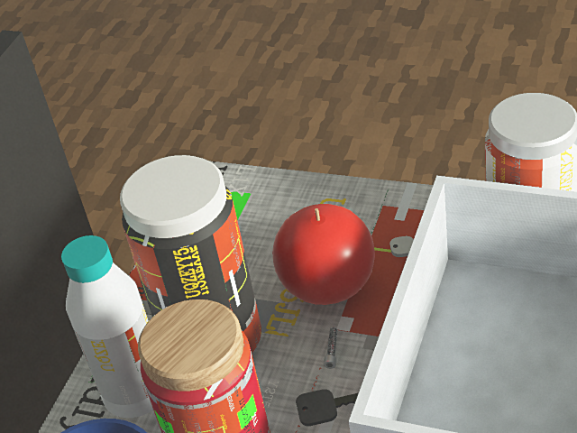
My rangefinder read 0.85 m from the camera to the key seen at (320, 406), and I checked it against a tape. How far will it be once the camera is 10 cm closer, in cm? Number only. 75
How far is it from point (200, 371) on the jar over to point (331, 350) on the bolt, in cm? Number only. 20.5
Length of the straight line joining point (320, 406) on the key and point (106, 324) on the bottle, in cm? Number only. 18.2
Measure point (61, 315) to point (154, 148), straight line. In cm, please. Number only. 155.5
